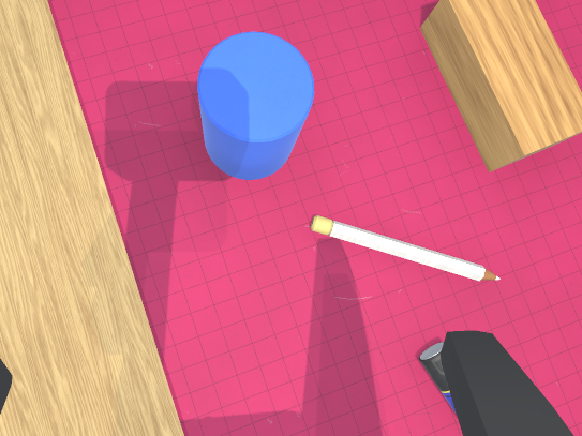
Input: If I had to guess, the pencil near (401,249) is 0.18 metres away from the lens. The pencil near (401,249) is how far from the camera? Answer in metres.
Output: ~0.231 m
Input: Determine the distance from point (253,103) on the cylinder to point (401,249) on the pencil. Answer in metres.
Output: ~0.099 m
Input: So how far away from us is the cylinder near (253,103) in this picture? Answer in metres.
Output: ~0.179 m
